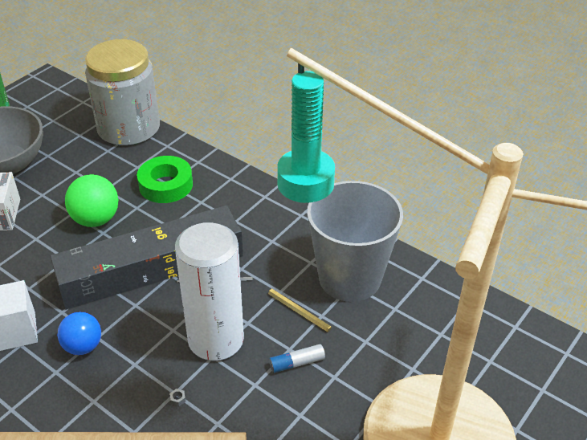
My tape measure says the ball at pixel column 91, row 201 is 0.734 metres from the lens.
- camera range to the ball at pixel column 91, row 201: 0.734 metres
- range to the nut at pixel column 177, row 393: 0.626 metres
